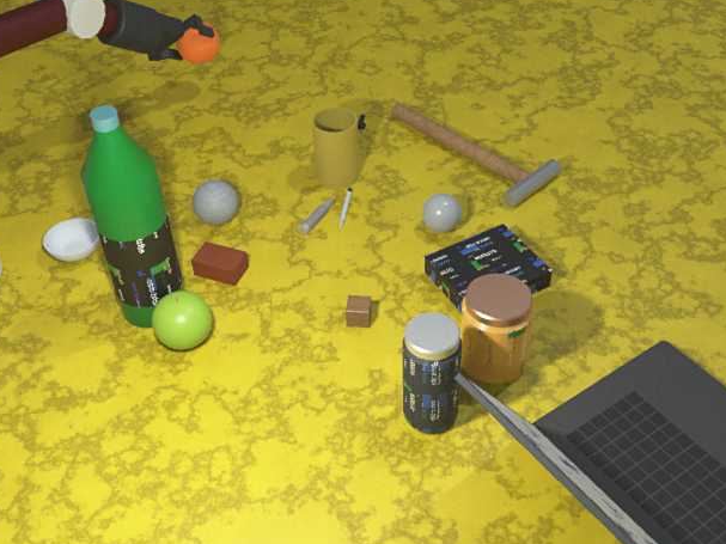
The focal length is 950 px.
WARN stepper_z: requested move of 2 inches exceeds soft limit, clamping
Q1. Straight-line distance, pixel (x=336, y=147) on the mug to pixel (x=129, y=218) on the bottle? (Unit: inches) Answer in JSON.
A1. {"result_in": 15.1}

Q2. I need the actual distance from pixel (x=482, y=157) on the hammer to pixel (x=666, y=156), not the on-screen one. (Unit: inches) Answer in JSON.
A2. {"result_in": 11.5}

